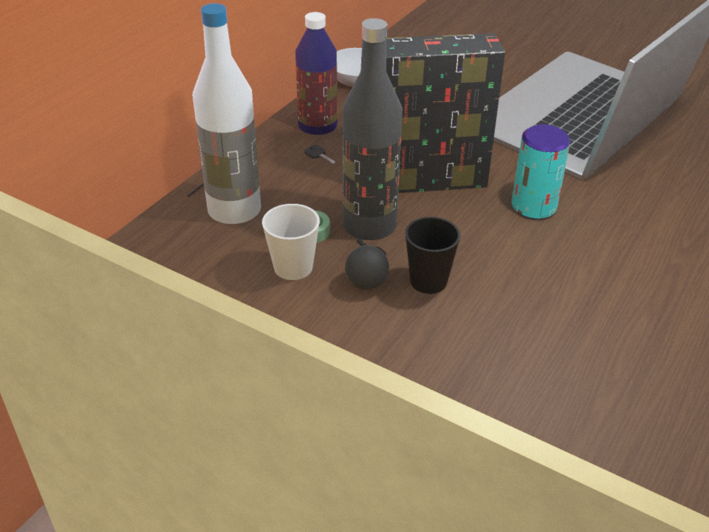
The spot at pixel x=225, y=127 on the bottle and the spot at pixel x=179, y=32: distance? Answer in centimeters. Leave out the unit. 58
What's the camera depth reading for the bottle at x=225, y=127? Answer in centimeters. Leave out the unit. 112.1
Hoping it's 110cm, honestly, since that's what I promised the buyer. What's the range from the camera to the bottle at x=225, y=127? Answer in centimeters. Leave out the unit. 112.1
